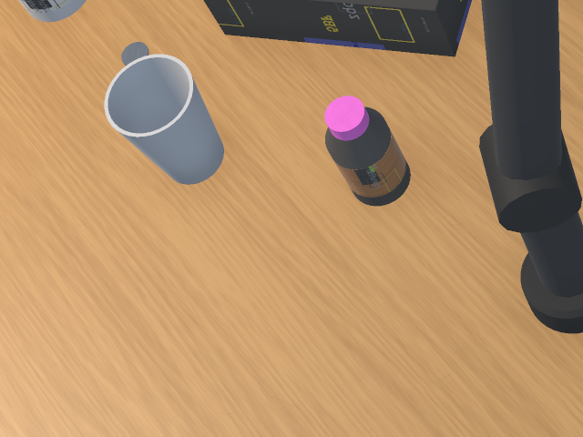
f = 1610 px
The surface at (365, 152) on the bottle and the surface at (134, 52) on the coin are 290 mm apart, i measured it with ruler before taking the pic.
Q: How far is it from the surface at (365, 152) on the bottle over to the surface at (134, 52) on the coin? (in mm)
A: 290 mm.
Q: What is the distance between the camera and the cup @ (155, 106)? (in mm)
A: Roughly 1269 mm.
